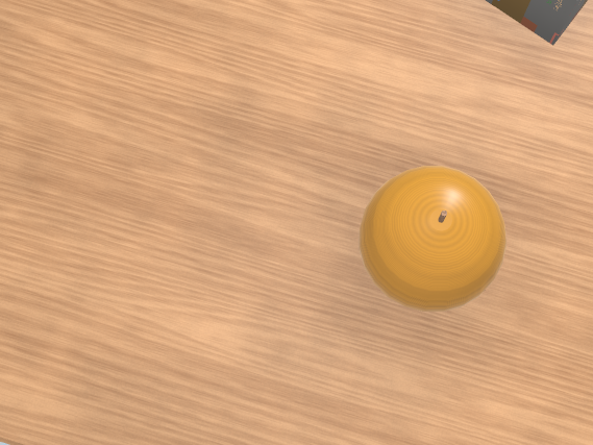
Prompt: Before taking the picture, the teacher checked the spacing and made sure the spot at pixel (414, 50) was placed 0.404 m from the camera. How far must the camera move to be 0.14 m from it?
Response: 0.264 m

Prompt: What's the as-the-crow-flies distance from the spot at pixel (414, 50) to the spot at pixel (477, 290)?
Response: approx. 0.11 m

